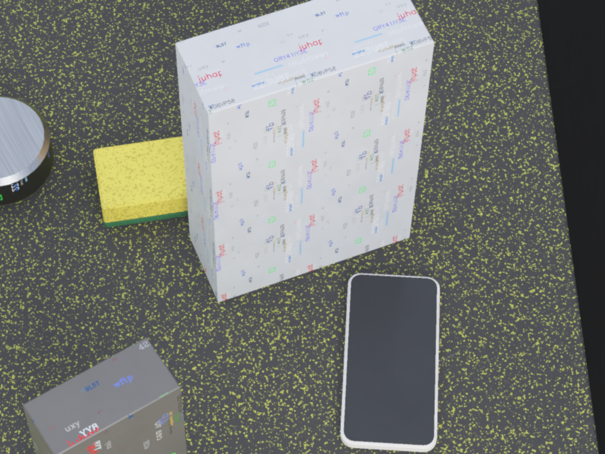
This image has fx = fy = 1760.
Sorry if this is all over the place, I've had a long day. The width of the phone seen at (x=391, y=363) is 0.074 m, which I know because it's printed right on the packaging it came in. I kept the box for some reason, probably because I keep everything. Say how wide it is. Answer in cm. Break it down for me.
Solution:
Actual size: about 7.4 cm (given)
There's nothing to calculate: the width is 7.4 cm.
